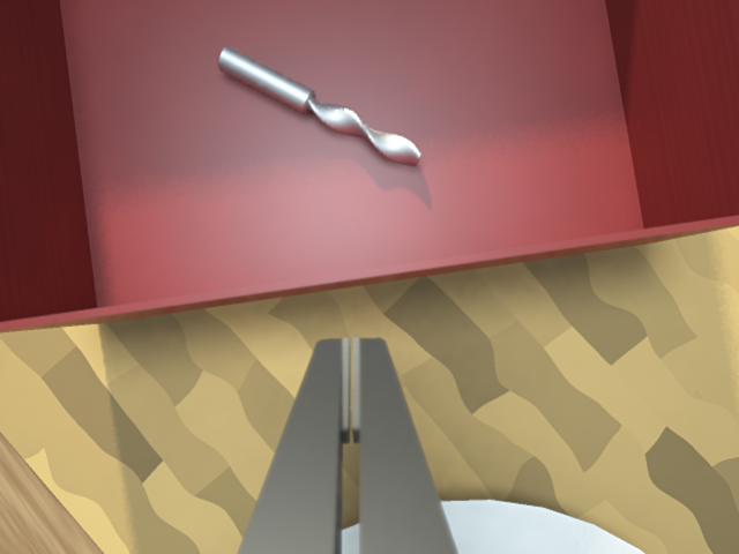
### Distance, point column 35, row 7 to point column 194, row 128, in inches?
2.8 in.

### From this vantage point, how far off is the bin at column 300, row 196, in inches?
8.3 in.

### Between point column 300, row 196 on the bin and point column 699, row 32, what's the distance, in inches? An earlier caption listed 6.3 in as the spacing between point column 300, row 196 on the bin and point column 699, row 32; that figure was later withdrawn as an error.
5.9 in.

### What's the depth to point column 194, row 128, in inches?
8.3 in.

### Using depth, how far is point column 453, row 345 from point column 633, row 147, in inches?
4.3 in.

